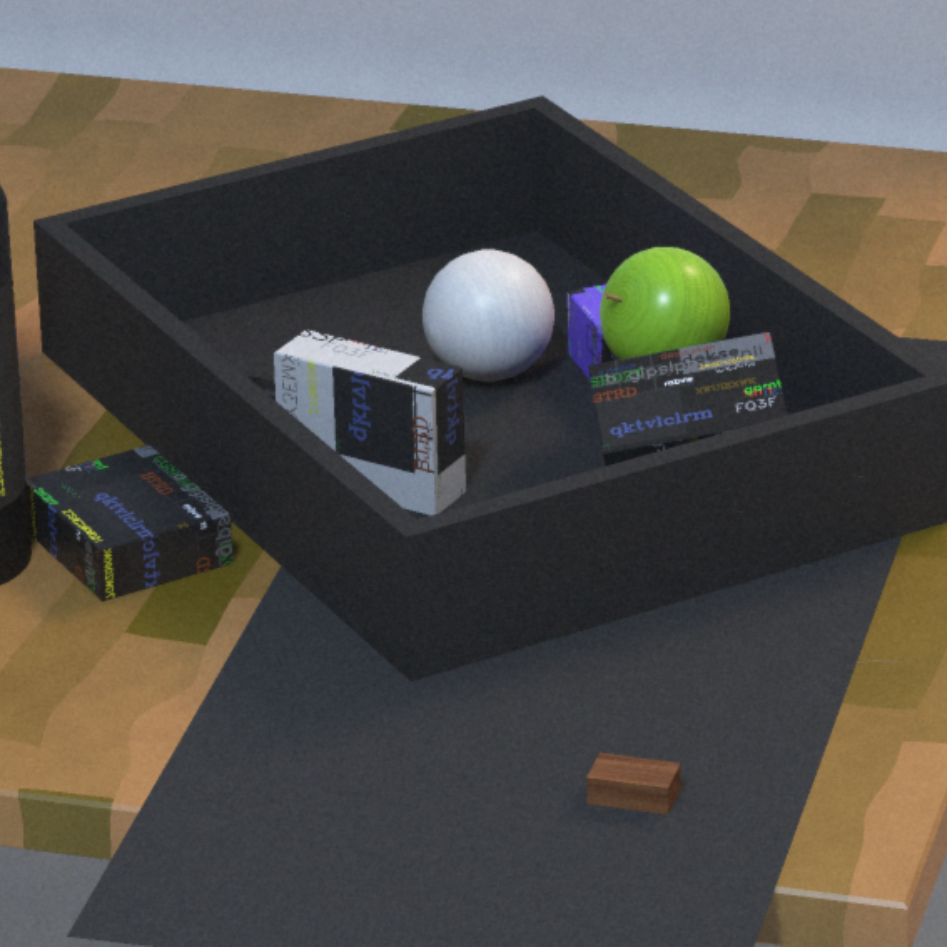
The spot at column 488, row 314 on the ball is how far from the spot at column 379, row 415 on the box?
The Euclidean distance from the spot at column 379, row 415 on the box to the spot at column 488, row 314 on the ball measures 12 centimeters.
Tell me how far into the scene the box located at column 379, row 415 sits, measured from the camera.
In camera coordinates, the box located at column 379, row 415 has a depth of 251 centimeters.
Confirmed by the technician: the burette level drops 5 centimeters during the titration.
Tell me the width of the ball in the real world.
Edge to edge, the ball spans 7 centimeters.
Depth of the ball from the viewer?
The camera is separated from the ball by 260 centimeters.
